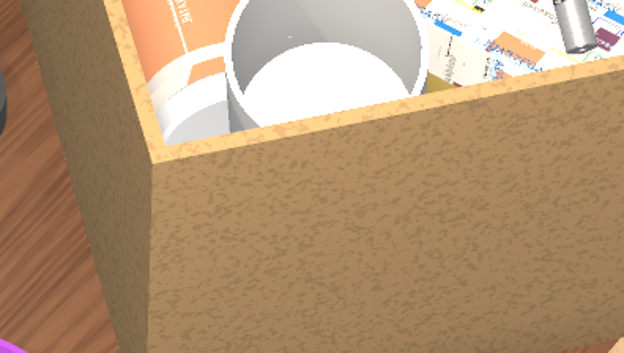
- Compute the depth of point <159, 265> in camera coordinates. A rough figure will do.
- 5 ft.
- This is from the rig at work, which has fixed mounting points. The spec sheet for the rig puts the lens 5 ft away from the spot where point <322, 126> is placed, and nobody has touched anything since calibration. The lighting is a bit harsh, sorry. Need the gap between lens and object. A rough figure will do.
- 5 ft.
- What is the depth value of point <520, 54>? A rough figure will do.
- 6 ft.
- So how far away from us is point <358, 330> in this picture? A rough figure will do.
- 5 ft.
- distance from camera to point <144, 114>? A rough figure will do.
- 5 ft.
